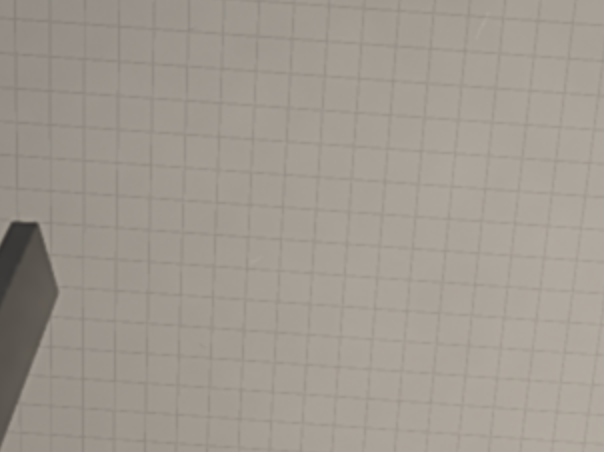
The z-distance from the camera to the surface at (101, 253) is 22 cm.
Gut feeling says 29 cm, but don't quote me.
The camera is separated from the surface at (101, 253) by 22 cm.
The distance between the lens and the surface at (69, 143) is 21 cm.
